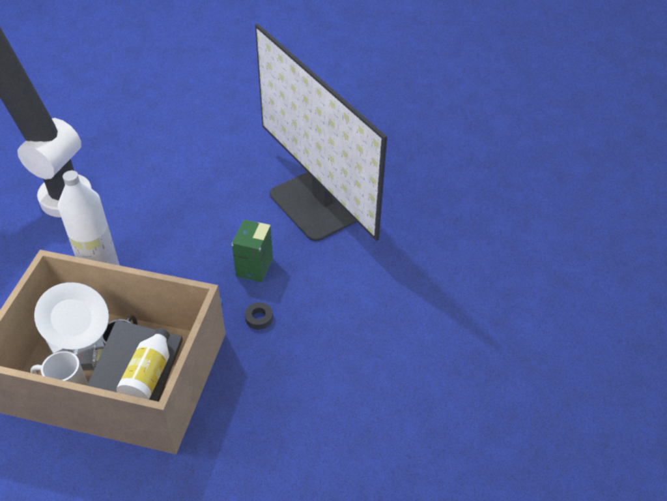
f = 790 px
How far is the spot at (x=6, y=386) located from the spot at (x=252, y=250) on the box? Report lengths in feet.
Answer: 1.9 ft
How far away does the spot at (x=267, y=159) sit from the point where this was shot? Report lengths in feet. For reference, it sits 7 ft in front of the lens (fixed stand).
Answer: 7 ft
